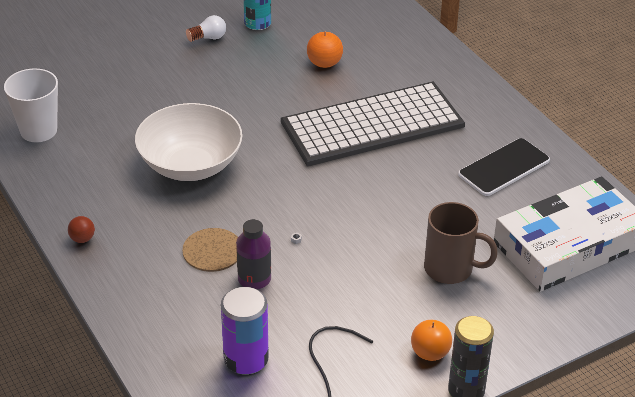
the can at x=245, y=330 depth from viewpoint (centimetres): 183
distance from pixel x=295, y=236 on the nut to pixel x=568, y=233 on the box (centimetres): 43
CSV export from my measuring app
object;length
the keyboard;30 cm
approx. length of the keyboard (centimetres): 30
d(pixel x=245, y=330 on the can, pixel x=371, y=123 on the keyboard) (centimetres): 60
